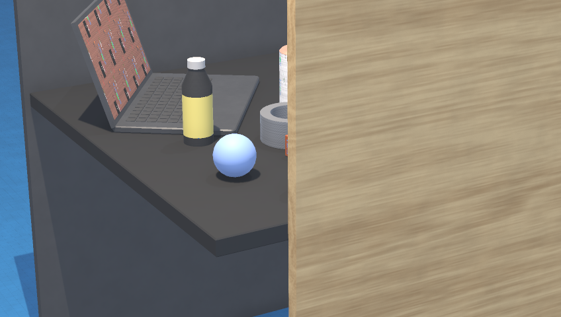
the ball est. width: 0.07 m
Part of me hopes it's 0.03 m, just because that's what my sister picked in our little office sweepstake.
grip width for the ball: 0.07 m
